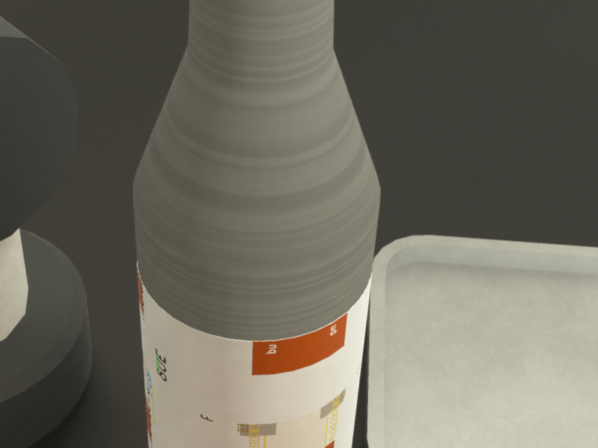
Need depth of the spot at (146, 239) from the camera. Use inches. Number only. 10.8
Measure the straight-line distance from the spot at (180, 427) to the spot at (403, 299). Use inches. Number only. 6.3
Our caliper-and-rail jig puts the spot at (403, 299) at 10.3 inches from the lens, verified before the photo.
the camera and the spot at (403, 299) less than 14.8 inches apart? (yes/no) yes
